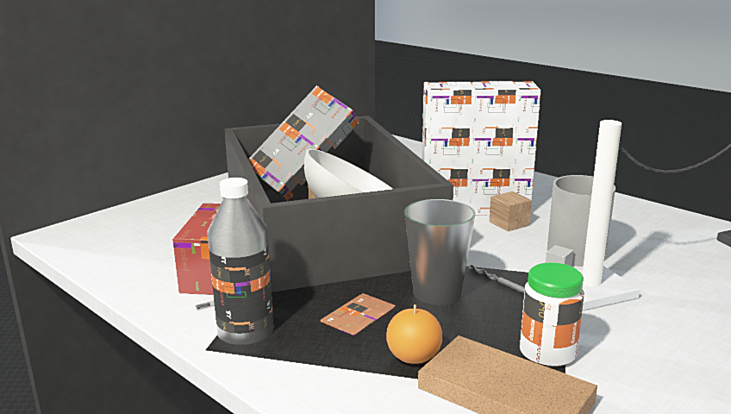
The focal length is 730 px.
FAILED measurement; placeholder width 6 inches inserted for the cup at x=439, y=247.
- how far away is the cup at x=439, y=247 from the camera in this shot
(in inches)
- 35 inches.
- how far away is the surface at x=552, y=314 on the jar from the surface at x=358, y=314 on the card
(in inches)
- 10 inches.
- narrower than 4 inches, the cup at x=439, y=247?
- Yes.
